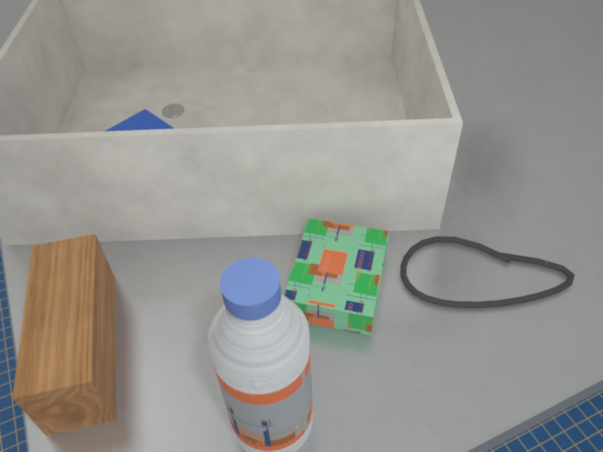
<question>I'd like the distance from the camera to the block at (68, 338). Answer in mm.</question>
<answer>382 millimetres</answer>
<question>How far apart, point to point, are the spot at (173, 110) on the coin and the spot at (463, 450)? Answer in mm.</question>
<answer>465 millimetres</answer>
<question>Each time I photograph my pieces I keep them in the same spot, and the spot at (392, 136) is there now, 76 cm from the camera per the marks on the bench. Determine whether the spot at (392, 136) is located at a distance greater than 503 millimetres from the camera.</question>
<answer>yes</answer>
